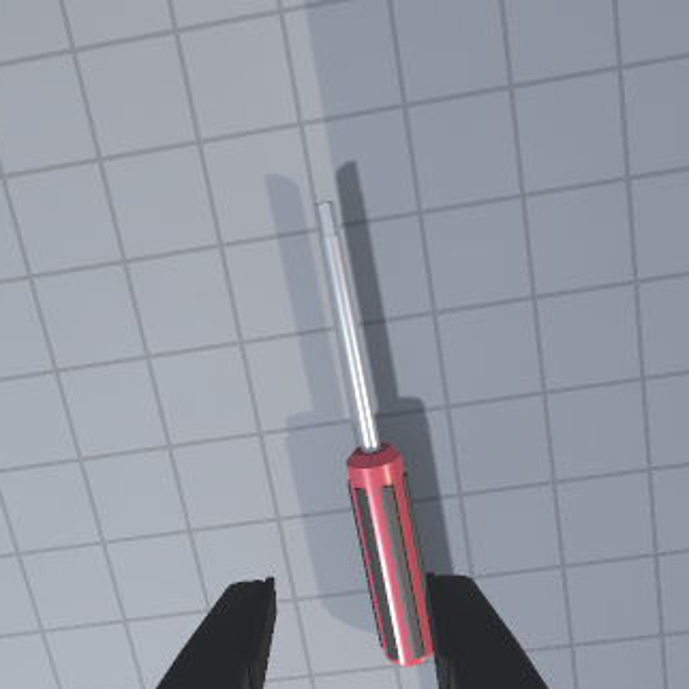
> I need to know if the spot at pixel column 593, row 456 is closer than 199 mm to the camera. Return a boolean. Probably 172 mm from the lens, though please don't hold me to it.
false
